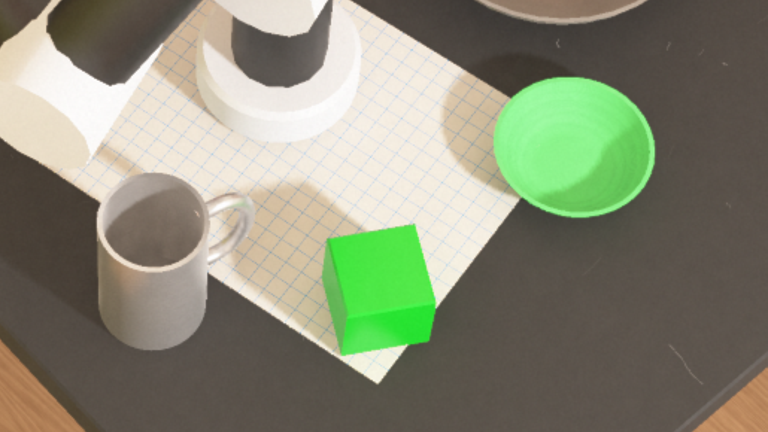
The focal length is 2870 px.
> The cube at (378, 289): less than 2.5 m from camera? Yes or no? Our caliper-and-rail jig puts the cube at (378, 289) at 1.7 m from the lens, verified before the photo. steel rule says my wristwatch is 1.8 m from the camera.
yes
